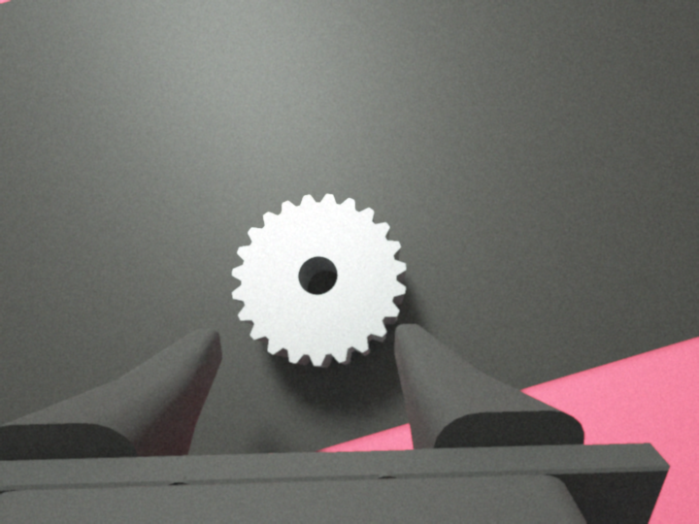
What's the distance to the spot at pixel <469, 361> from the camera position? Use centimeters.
approximately 14.8cm
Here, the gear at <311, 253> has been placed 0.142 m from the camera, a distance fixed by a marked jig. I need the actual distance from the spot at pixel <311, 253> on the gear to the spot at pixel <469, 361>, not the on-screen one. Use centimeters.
approximately 6.7cm
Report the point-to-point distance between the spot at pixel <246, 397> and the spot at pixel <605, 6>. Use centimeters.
approximately 21.9cm
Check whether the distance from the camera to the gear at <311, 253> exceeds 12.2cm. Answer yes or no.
yes
